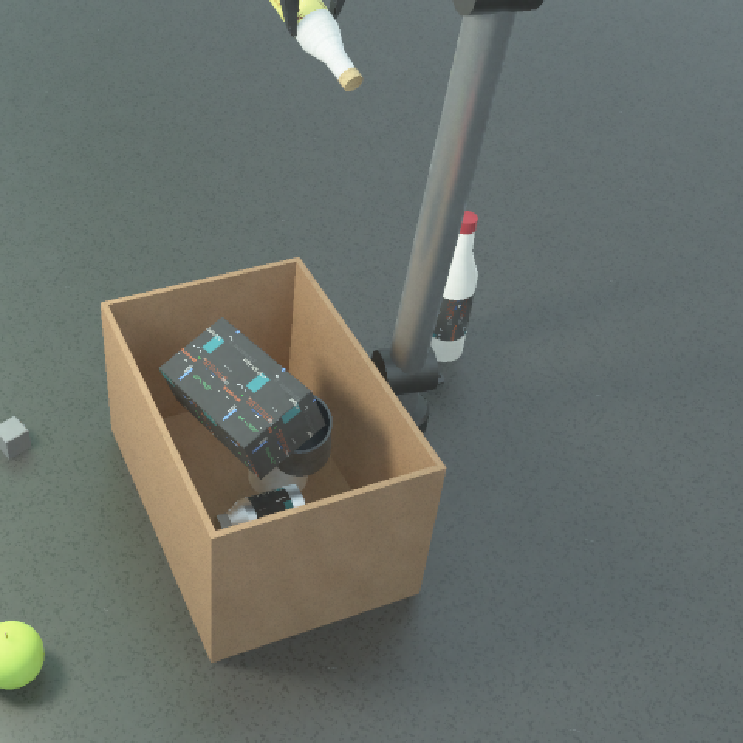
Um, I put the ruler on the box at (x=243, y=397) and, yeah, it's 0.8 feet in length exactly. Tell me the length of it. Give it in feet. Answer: 0.8 feet
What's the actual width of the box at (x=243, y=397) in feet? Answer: 0.5 feet
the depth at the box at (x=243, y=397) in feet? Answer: 5.5 feet
